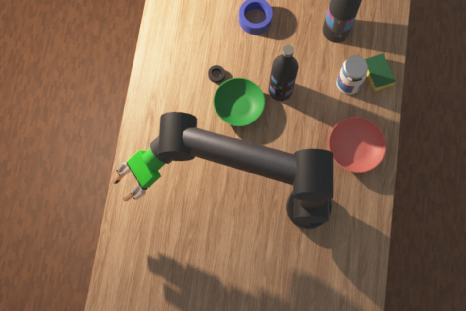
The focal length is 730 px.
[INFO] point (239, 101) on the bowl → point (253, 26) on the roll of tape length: 0.24 meters
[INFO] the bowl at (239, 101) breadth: 0.16 meters
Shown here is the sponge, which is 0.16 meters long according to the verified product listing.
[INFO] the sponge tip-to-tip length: 0.16 meters
